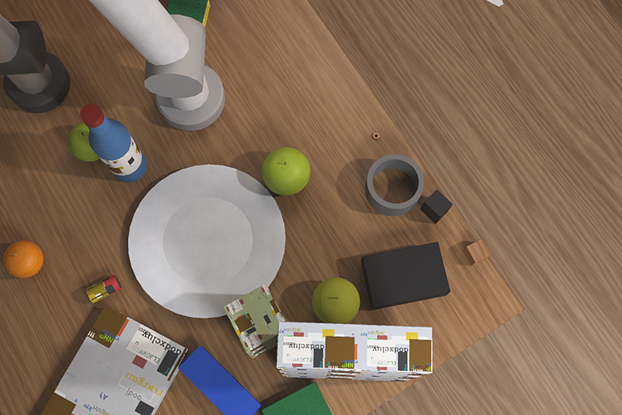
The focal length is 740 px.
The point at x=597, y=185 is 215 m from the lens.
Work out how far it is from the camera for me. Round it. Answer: I think there's been a mix-up: it looks like 215 centimeters, not 215 m.
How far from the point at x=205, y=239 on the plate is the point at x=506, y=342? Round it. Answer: About 112 centimeters
